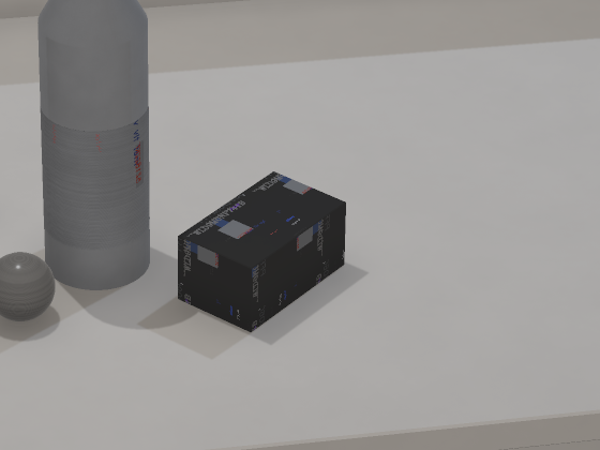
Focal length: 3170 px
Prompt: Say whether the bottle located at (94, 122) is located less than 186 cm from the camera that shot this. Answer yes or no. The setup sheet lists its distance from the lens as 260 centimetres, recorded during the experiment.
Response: no

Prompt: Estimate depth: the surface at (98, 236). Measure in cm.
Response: 266 cm

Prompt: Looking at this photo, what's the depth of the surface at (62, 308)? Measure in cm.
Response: 267 cm

